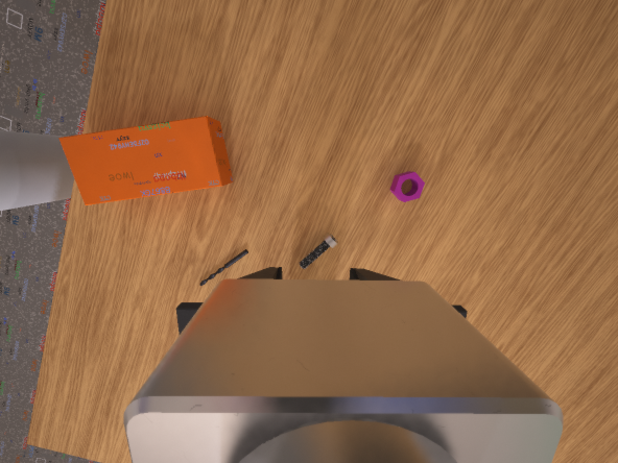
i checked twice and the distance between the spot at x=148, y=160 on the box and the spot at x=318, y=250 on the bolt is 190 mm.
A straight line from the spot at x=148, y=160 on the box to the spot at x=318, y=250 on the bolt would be 190 mm long.
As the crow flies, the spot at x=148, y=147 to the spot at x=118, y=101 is 76 mm.
